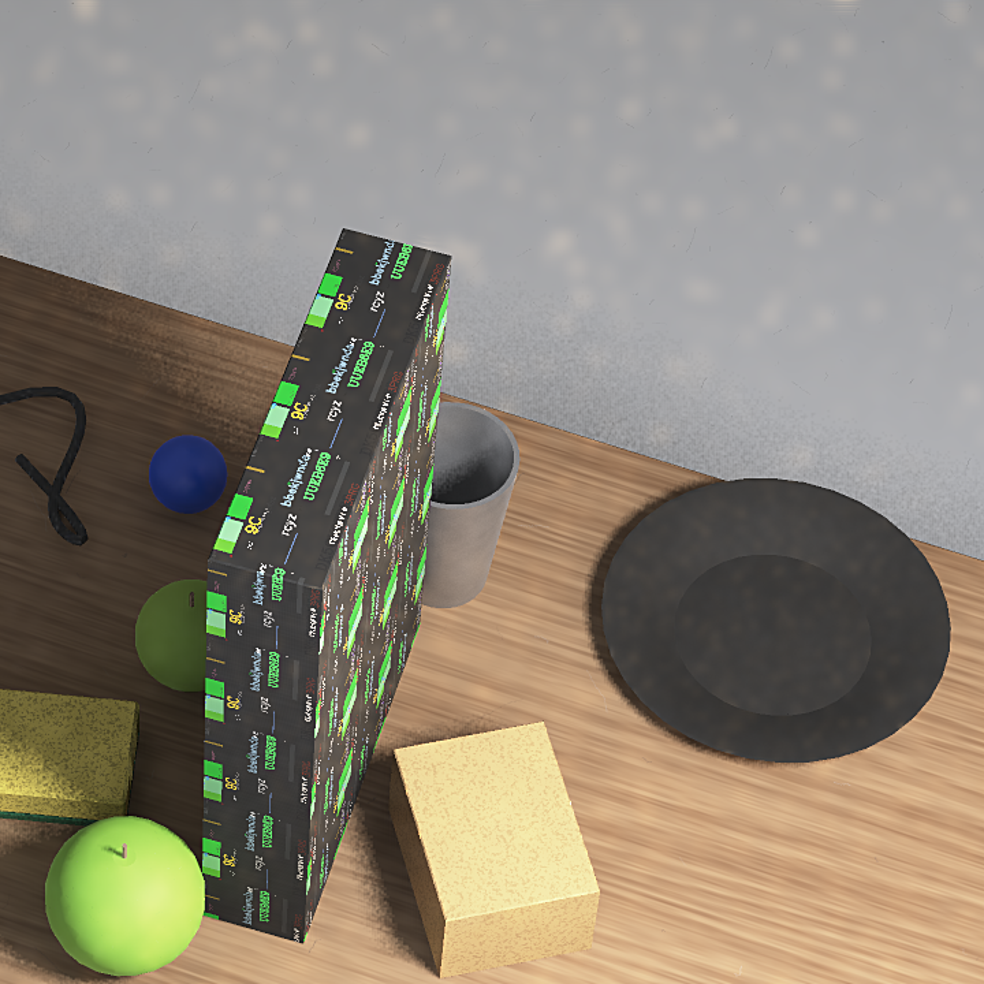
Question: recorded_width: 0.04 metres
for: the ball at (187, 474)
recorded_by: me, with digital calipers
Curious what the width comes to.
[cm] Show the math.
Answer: Physical span ≈ 4.0 cm, as given
No estimate is needed, so the answer is 4.0 cm.
